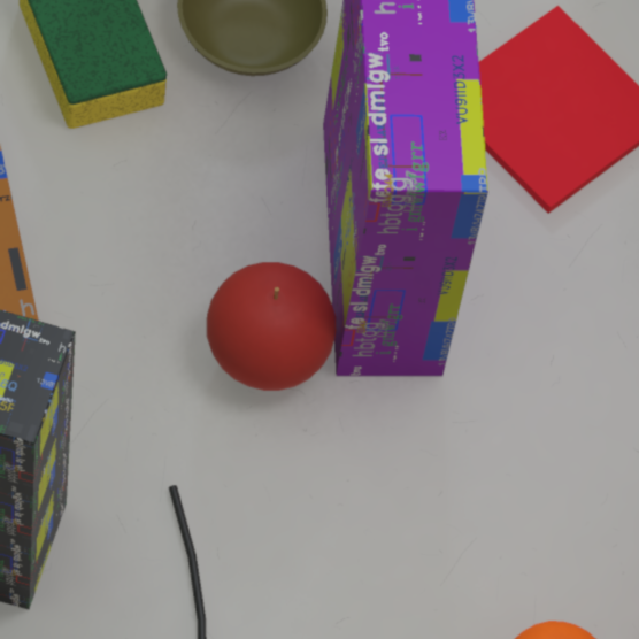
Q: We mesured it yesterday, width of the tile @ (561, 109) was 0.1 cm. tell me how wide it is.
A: That 0.1 cm doesn't fit this picture. I'd estimate 0.1 m.
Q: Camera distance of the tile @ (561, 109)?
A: 2.23 m.
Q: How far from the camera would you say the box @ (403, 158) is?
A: 1.95 m.
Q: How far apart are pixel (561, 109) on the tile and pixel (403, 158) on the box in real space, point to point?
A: 0.29 m.
